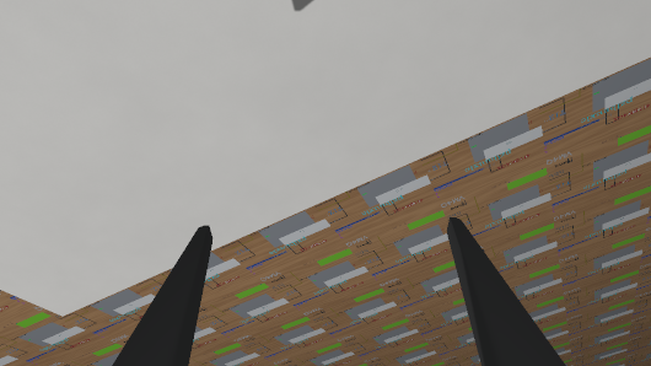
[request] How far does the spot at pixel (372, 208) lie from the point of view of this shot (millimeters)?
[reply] 1377
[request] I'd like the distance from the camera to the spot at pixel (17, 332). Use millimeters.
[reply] 1550
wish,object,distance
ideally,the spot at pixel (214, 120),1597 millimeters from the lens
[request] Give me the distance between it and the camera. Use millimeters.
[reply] 267
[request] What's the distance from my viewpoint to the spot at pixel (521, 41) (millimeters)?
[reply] 262
